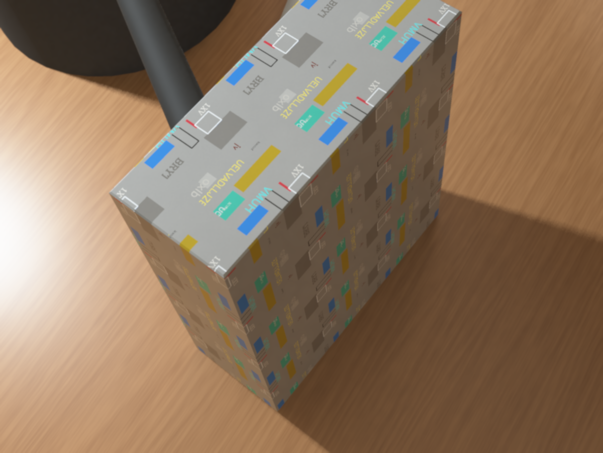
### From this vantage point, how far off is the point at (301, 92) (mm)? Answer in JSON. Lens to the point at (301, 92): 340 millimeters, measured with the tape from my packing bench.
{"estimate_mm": 340}

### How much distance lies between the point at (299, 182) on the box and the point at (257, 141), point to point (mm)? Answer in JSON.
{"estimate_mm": 25}

